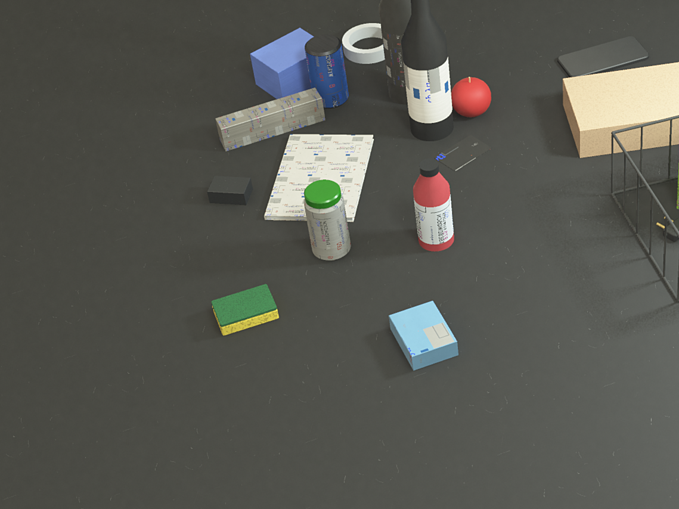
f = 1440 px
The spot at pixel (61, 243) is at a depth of 8 feet.
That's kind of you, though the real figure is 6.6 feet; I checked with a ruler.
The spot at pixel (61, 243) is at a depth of 6.6 feet.
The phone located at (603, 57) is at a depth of 7.1 feet.
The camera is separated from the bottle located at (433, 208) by 6.1 feet.
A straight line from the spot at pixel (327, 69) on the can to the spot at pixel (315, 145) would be 0.4 feet long.
